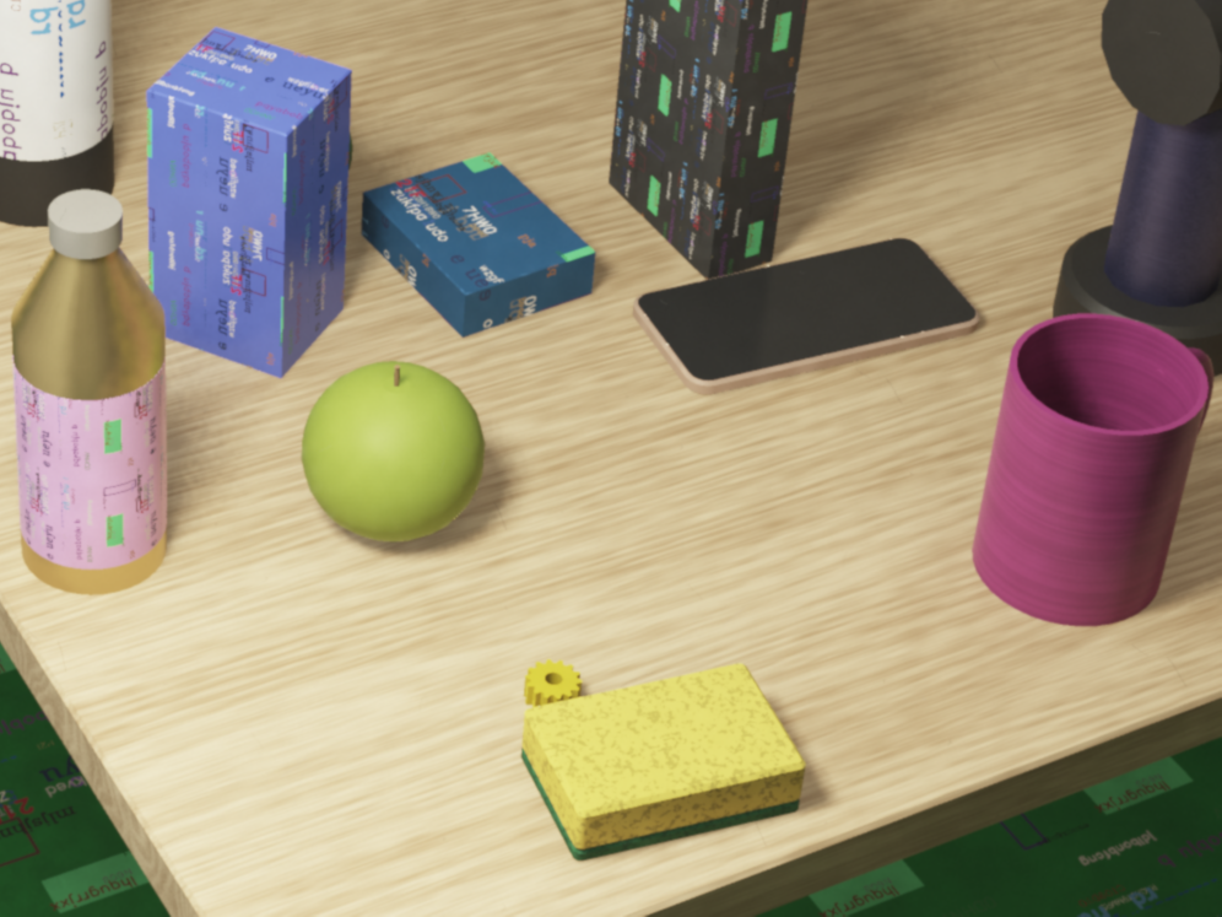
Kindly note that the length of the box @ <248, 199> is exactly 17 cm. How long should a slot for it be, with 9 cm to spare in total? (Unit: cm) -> 26 cm.
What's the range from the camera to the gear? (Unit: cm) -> 153 cm.
